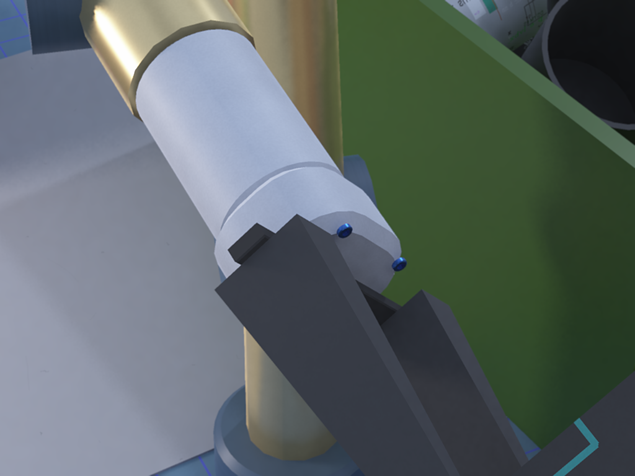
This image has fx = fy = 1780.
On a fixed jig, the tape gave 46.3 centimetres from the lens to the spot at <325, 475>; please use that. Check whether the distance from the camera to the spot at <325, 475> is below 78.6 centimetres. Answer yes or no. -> Yes
